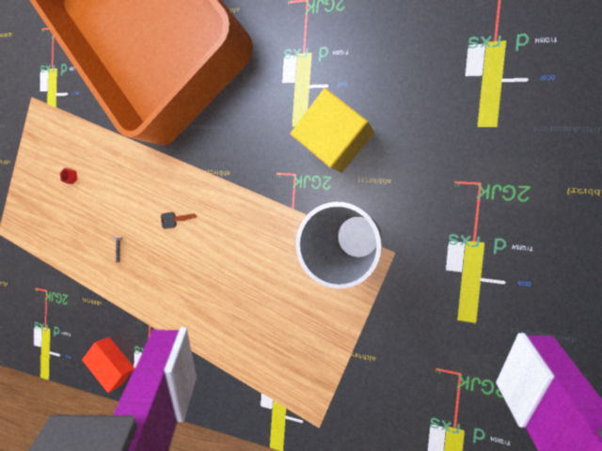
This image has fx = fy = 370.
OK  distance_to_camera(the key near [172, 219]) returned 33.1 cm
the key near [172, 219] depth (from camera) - 33.1 cm
